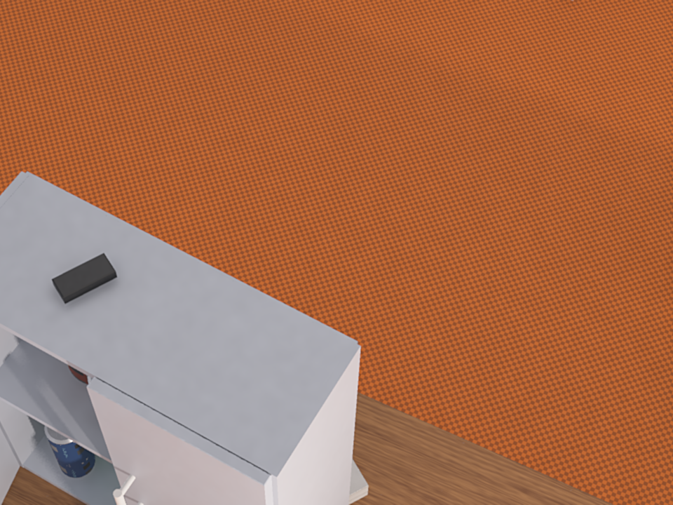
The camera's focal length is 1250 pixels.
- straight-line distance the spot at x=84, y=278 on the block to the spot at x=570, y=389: 5.6 ft.
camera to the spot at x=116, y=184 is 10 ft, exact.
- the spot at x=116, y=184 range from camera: 10 ft.
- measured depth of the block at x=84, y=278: 4.5 ft.
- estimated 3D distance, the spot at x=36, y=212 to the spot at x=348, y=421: 1.4 ft.
